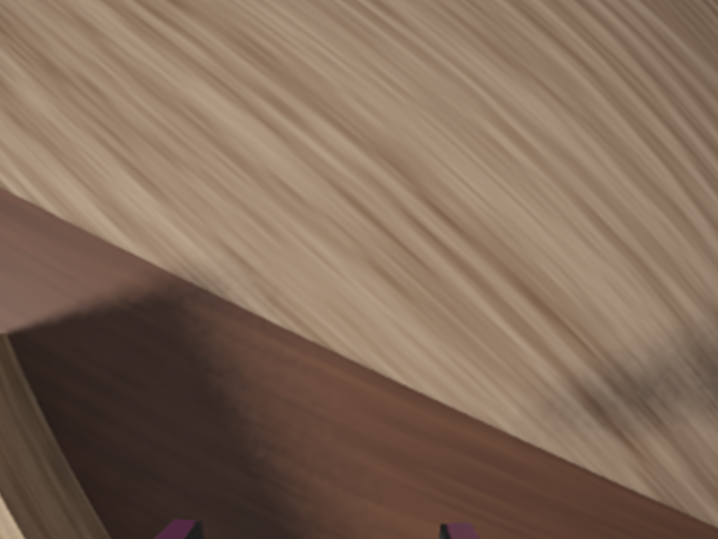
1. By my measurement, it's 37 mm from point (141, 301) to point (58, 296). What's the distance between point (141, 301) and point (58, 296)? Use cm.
From what you told me, 3.7cm.
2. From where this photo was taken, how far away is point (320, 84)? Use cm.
18.5cm.
